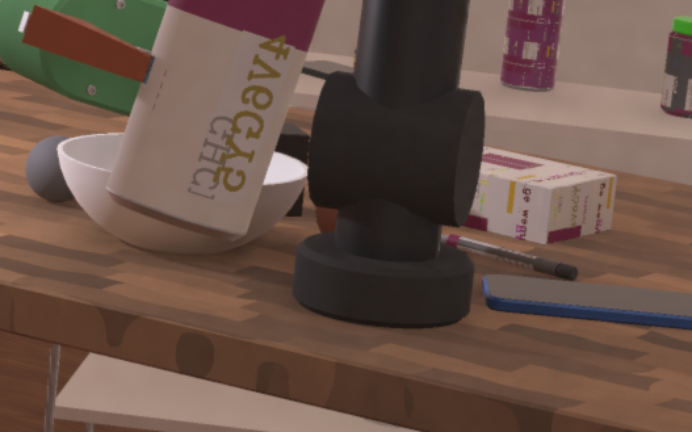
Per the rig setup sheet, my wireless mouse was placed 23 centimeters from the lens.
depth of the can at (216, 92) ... 140 centimeters
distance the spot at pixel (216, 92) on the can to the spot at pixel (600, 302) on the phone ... 56 centimeters
